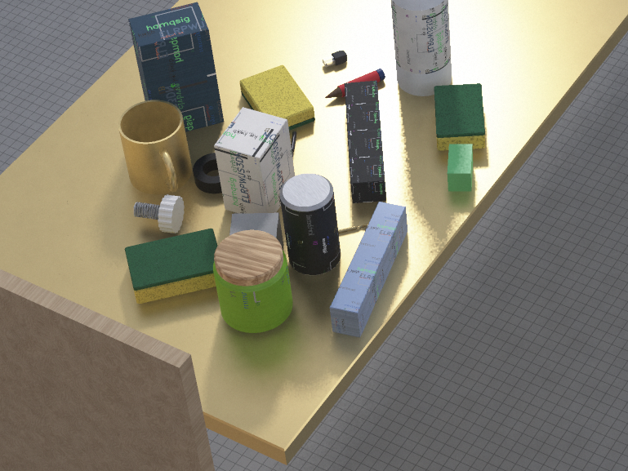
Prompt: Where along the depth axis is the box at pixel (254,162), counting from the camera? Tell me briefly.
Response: 244 cm or so.

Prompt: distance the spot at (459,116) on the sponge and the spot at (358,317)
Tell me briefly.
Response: About 38 cm, straight-line.

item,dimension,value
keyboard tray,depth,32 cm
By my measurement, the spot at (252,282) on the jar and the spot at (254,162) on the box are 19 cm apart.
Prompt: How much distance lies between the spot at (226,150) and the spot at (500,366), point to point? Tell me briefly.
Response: 111 cm

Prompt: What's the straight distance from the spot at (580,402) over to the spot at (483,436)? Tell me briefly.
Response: It comes to 18 cm.

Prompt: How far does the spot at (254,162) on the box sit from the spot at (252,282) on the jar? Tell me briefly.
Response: It comes to 19 cm.

